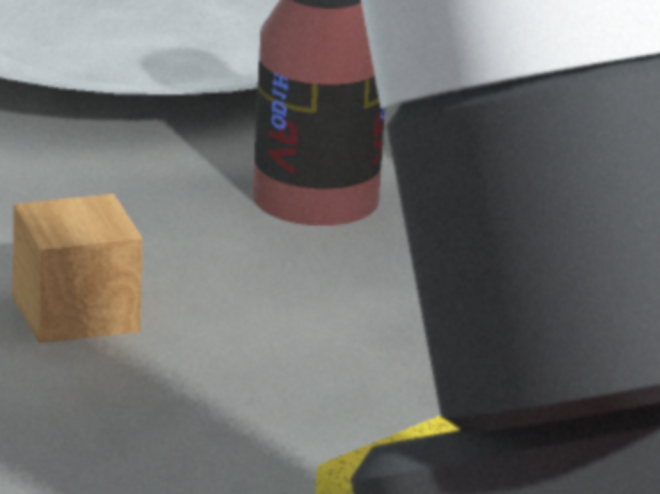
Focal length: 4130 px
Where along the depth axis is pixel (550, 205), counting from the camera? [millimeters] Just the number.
660

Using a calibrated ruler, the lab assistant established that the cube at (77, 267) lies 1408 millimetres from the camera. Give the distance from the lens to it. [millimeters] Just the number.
1408

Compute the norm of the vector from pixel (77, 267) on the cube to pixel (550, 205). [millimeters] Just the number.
758

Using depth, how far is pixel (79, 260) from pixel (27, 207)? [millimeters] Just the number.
35

